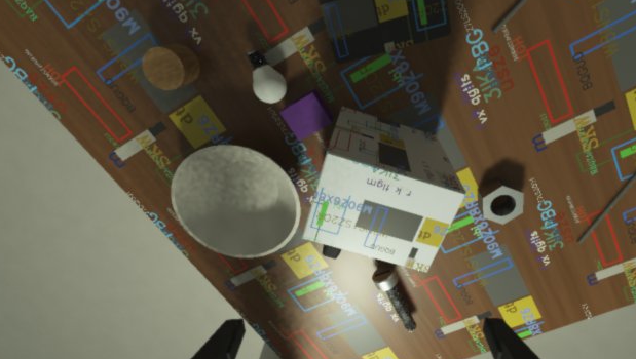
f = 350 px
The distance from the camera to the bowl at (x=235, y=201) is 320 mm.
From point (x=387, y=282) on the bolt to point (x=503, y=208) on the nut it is 121 mm.
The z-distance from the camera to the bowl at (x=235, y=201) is 320 mm.
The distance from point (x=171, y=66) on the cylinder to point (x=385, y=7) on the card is 155 mm.
